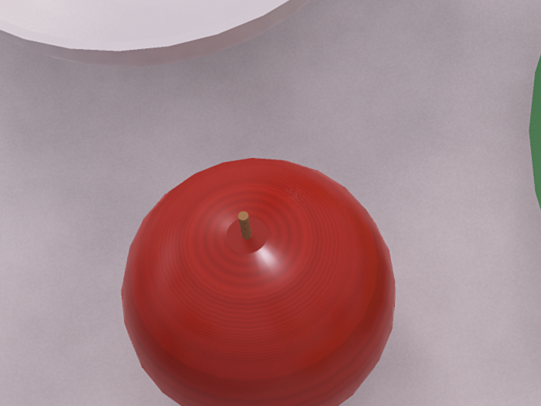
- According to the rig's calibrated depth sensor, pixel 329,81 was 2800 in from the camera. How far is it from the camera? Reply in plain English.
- About 21 in, going by the photo. Is 2800 in a typo?
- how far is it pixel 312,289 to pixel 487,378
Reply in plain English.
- They're about 3 in apart.
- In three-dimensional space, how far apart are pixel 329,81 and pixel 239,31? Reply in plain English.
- Looks like 2 in.
